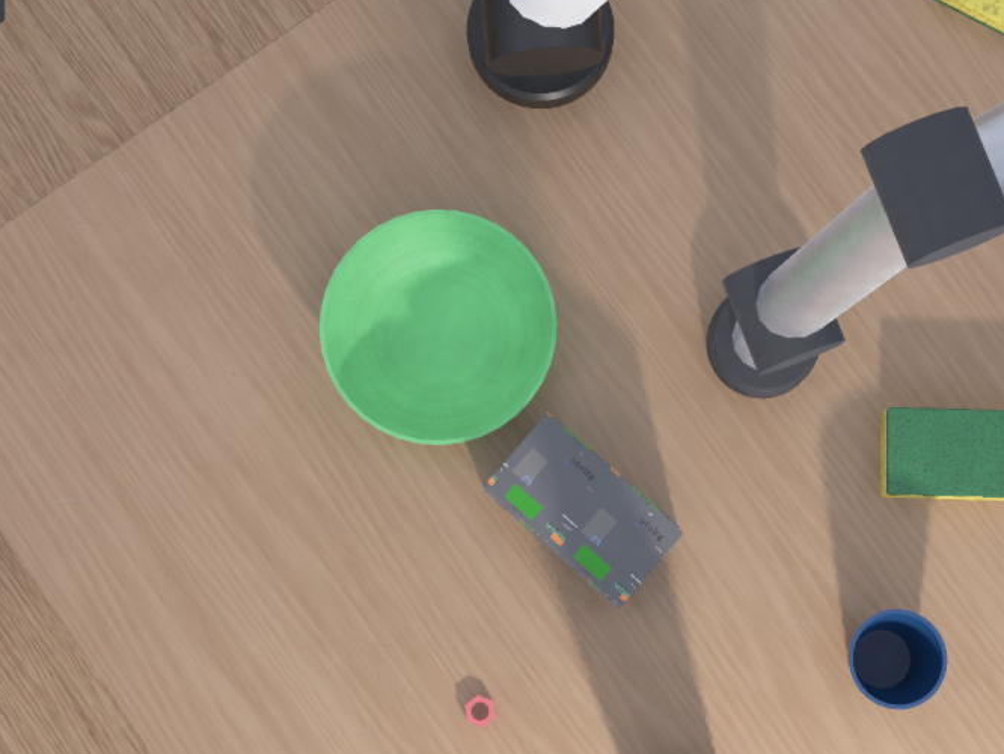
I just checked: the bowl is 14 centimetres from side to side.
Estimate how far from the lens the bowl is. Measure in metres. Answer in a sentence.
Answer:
The depth of the bowl is 1.47 meters.
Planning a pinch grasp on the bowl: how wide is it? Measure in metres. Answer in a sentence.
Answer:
The physical width of the bowl comes out to 0.14 meters.
